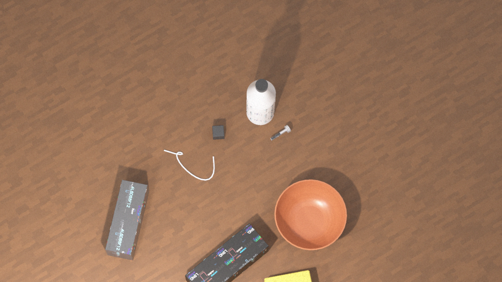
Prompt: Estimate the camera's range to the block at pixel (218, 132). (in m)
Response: 3.48 m.

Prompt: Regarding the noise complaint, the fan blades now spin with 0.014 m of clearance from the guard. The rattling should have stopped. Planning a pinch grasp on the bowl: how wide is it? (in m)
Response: 0.17 m.

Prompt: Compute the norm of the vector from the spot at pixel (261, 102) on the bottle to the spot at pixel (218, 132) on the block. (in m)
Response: 0.18 m.

